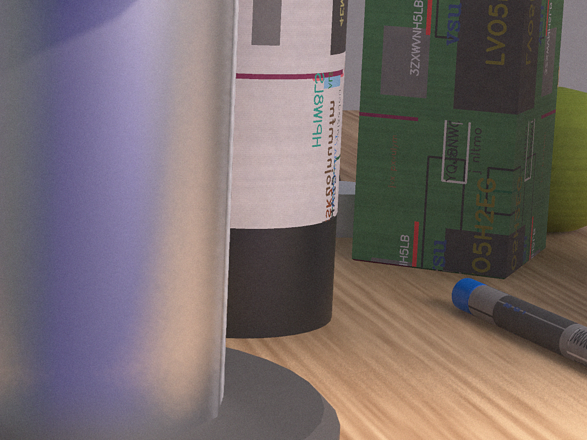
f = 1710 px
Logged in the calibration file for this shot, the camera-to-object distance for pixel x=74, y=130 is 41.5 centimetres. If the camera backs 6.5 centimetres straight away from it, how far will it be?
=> 48 centimetres
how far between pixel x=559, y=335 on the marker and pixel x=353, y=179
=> Approximately 41.9 centimetres
